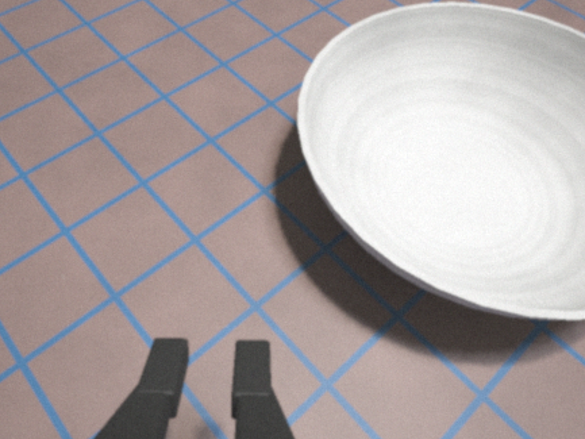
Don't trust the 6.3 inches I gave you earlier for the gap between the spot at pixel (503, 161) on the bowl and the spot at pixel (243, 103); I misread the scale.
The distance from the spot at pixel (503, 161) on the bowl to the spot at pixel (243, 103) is 6.2 inches.
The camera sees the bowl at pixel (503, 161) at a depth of 10.2 inches.
